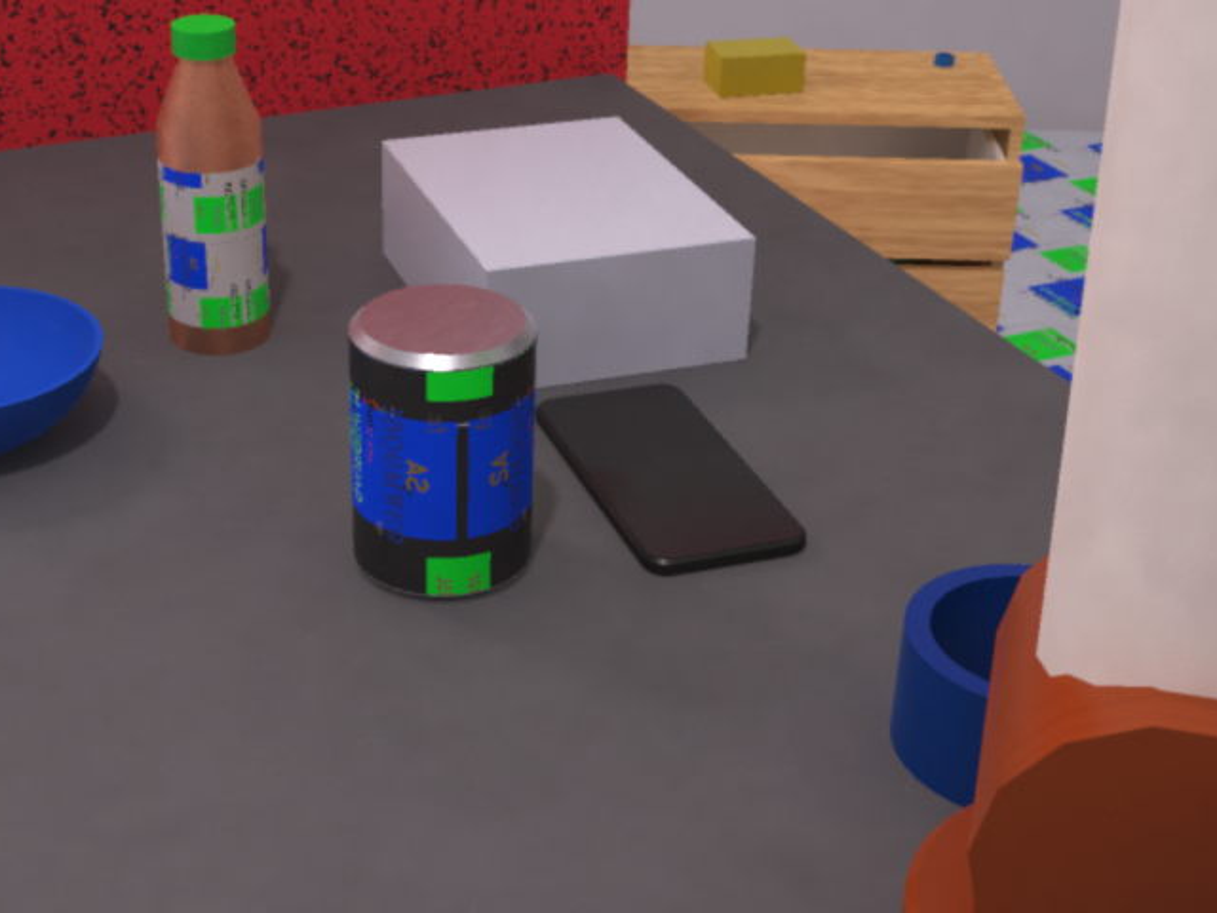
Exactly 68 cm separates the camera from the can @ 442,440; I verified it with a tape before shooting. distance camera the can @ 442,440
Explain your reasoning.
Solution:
Distance ≈ 68.0 cm (your figure)
So the depth is 68.0 cm.
